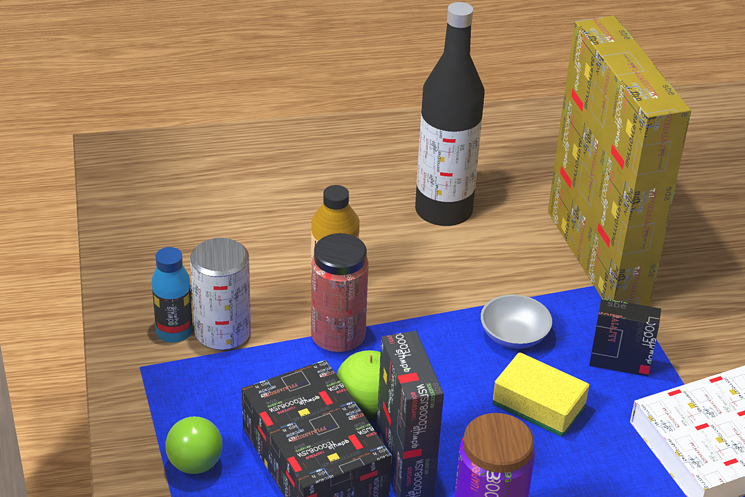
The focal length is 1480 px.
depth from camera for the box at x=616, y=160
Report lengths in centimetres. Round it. About 170 cm
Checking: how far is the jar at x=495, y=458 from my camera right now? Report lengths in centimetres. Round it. About 141 cm
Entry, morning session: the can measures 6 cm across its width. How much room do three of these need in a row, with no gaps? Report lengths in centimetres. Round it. 18 cm
